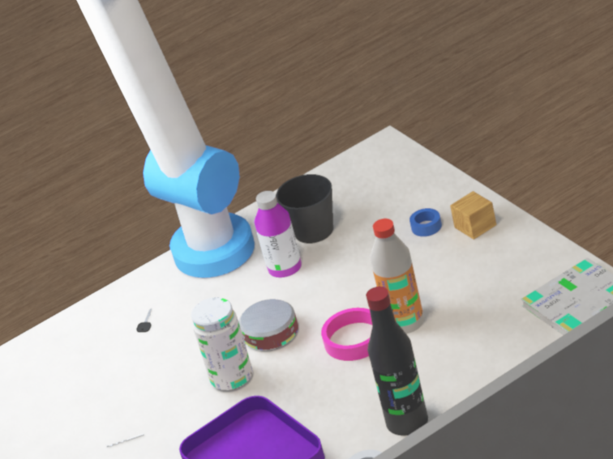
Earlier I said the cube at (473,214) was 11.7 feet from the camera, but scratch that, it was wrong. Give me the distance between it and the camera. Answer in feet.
Around 9.6 feet.
